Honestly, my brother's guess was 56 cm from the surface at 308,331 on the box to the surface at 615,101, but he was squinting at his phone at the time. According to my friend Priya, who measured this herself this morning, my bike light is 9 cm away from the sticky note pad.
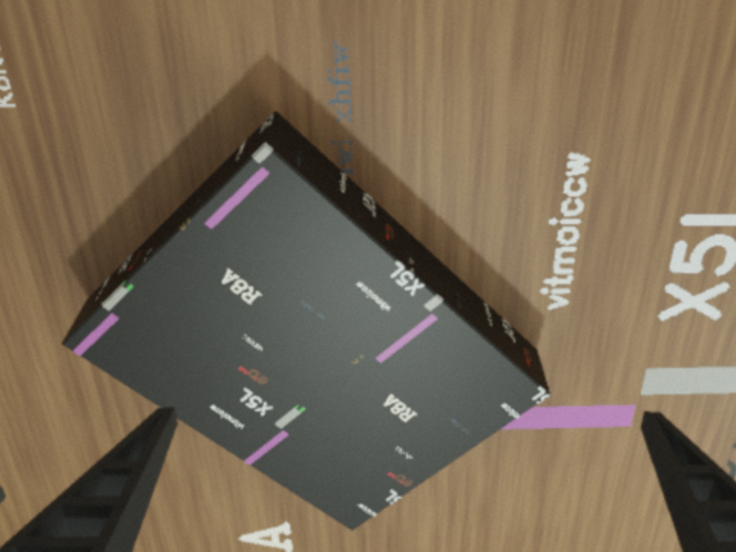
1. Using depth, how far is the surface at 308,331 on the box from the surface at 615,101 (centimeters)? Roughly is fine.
14 cm.
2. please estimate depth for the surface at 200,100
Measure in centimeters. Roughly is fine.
27 cm.
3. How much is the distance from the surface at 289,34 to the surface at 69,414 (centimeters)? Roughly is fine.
20 cm.
